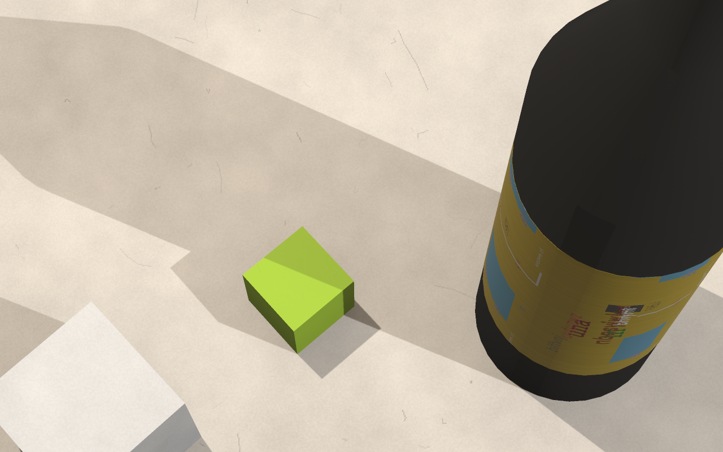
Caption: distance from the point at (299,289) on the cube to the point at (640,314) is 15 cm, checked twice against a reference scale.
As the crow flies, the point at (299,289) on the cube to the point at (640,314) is 15 cm.
